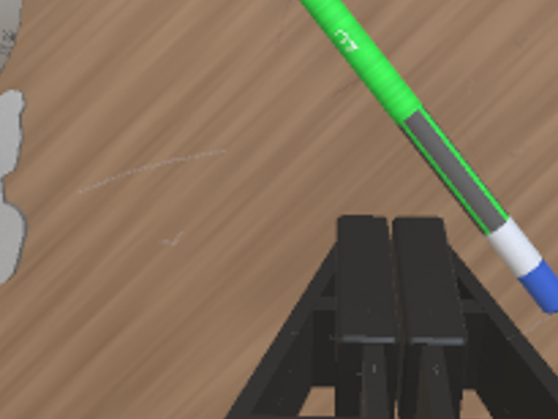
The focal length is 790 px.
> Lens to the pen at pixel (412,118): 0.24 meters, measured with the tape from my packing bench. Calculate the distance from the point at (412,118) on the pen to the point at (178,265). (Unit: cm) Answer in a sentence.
The vector from the point at (412,118) on the pen to the point at (178,265) has a length of 8.8 cm.
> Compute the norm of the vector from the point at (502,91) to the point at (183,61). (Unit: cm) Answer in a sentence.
The vector from the point at (502,91) to the point at (183,61) has a length of 10.3 cm.
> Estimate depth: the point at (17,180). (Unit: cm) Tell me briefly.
The depth of the point at (17,180) is 25.7 cm.
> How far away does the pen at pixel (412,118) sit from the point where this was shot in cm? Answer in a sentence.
Along the camera's viewing axis, the pen at pixel (412,118) is 24 cm out.
